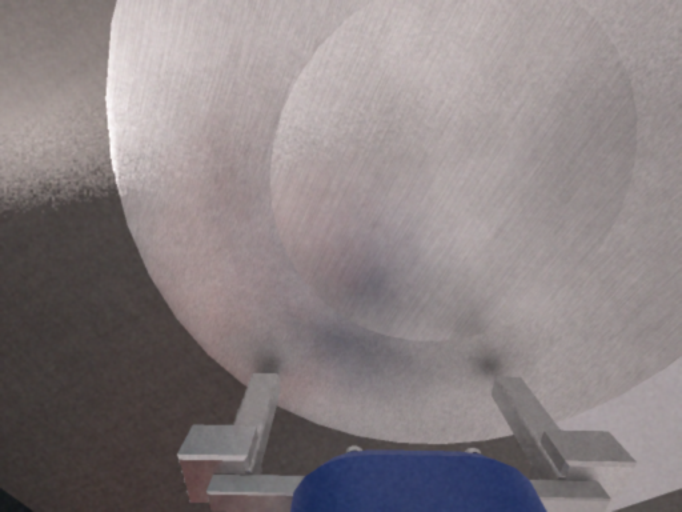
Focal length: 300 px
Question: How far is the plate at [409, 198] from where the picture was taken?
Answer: 0.125 m

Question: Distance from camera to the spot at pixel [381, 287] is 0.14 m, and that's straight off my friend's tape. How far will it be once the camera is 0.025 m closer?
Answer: 0.115 m

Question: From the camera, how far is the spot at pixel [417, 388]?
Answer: 0.152 m

